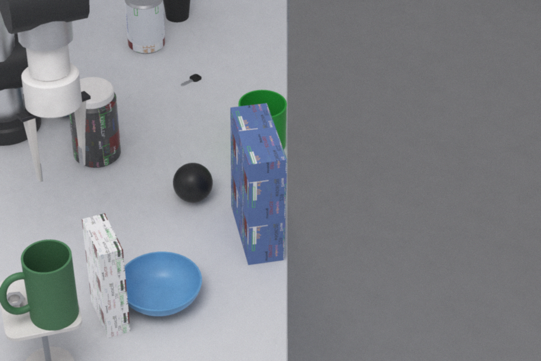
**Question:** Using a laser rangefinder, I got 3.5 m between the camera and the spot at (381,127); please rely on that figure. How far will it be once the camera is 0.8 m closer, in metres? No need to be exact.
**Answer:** 2.7 m.

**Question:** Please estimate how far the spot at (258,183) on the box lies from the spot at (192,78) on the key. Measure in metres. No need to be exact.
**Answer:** 0.6 m.

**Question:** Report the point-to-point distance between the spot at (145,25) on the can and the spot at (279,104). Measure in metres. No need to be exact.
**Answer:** 0.4 m.

